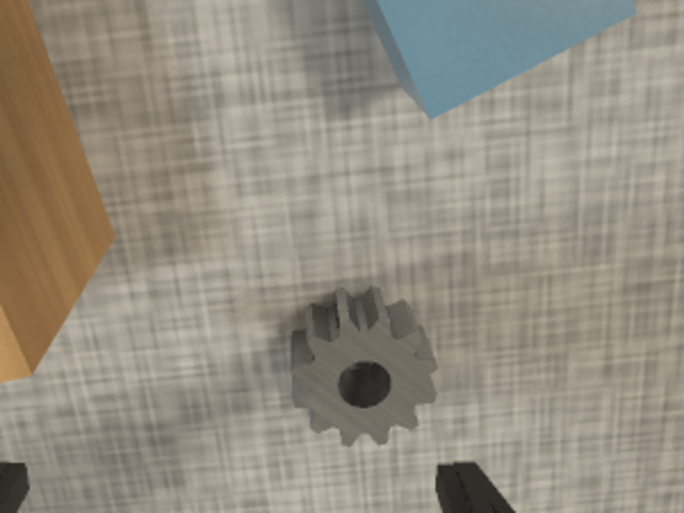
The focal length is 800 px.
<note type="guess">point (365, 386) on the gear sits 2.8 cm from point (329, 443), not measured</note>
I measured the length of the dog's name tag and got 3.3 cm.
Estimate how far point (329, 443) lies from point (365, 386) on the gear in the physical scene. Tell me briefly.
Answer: Around 2.3 cm.
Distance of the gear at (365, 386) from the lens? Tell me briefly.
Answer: Roughly 17.2 cm from the viewpoint.
